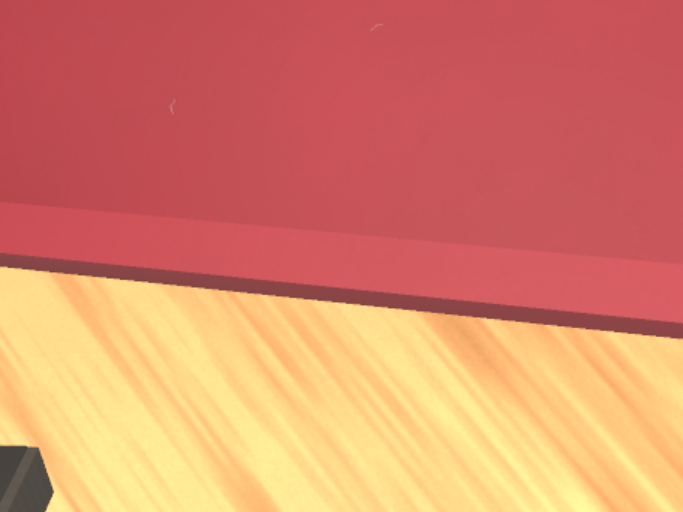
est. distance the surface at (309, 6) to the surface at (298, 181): 0.04 m
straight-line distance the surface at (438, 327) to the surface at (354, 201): 0.03 m
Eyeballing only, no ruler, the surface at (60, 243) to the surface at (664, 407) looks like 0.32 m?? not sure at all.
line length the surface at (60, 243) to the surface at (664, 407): 0.1 m
